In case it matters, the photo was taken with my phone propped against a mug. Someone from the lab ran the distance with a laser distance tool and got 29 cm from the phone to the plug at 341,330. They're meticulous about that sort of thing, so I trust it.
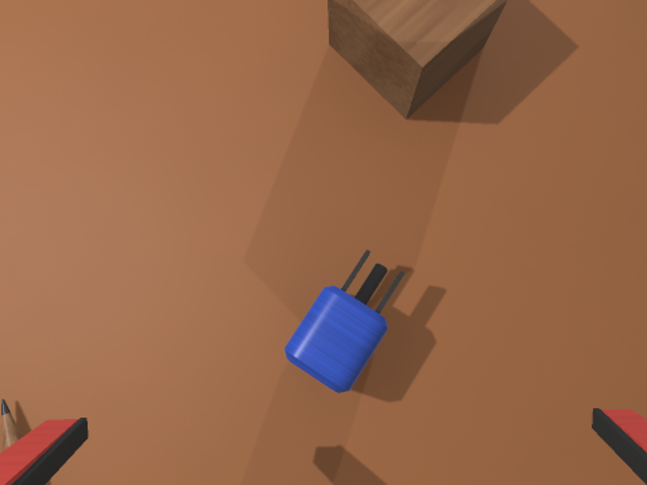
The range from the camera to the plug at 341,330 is 29 cm.
